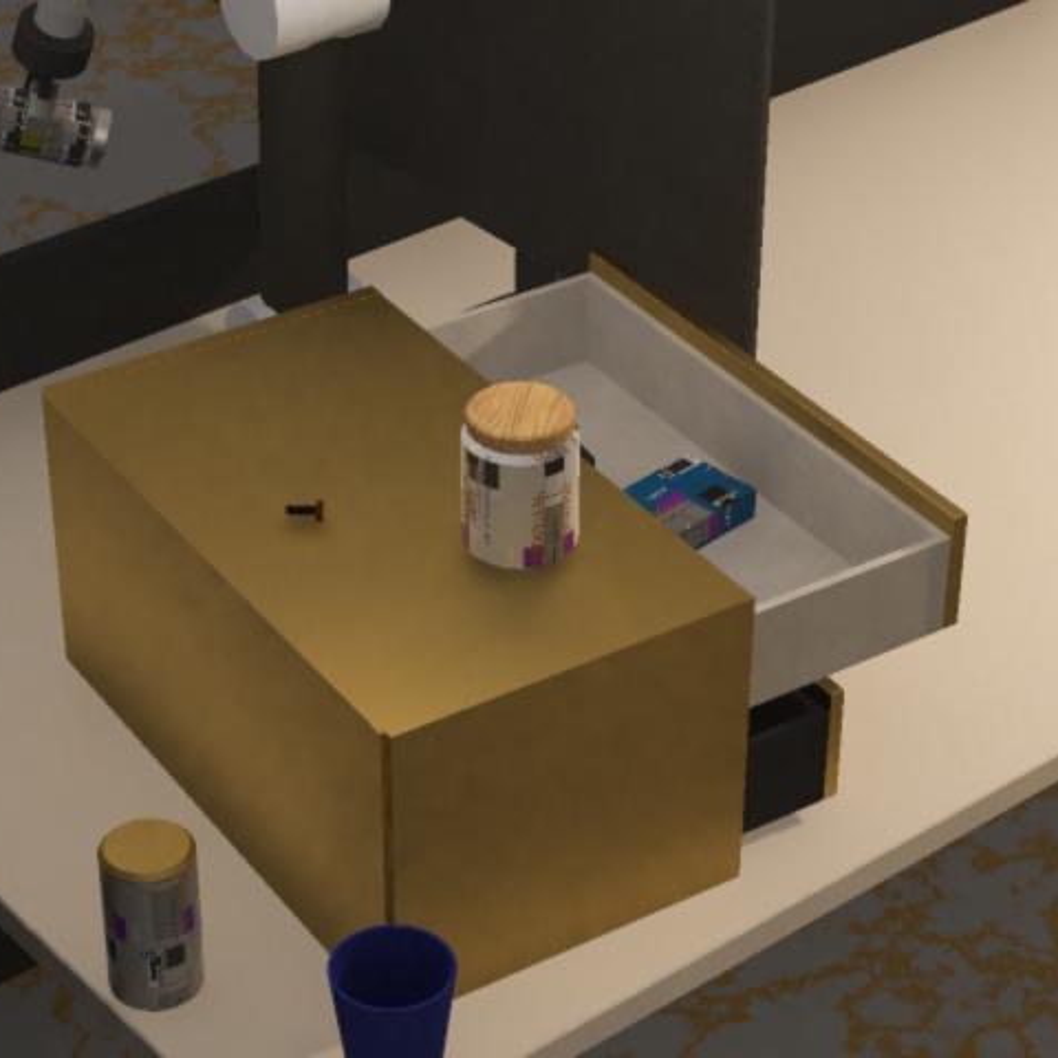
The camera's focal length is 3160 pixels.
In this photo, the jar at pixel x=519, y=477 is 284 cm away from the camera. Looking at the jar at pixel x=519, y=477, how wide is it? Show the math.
Distance from the camera ≈ 284.0 cm (given)
Edges: (461, 476), (578, 476)
Apparent span = 578 - 461 = 117 px
True span = distance from the camera × apparent span / focal length = 284.0 × 117 / 3160 = 10.5 cm
